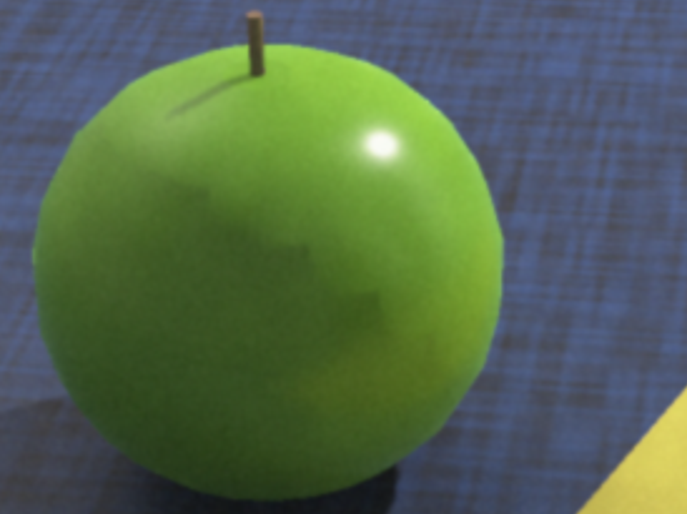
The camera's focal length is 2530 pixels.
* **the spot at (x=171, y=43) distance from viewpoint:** 588 mm
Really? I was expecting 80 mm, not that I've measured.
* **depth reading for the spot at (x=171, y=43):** 588 mm
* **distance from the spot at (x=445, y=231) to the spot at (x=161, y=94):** 50 mm
